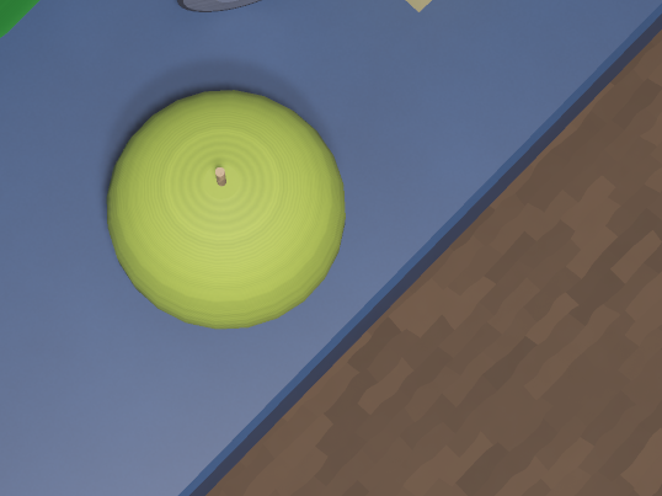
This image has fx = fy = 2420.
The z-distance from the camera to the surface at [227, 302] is 64.1 centimeters.
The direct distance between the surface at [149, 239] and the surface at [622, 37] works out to 16 centimeters.
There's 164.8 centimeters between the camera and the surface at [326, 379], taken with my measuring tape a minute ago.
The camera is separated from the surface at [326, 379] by 164.8 centimeters.
